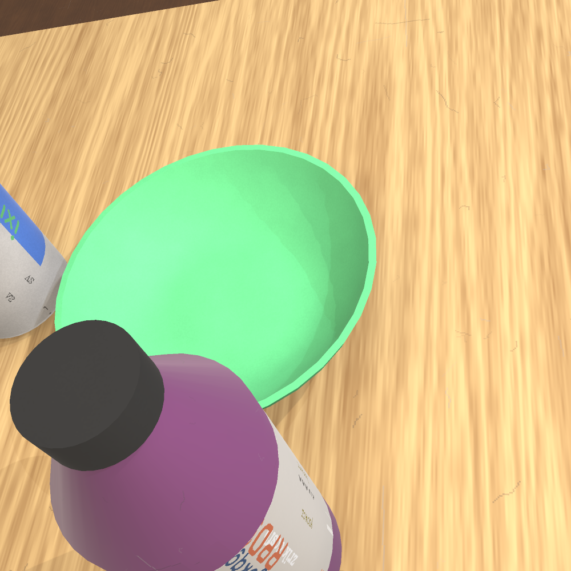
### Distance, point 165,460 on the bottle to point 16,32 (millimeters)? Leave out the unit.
2031

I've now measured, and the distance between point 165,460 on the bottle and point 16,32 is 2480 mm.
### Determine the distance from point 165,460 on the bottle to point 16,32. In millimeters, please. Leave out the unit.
2480

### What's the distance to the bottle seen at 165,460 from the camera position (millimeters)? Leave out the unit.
203

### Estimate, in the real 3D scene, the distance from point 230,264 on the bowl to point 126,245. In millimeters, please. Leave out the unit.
61

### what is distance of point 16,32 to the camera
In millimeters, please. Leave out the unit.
2381

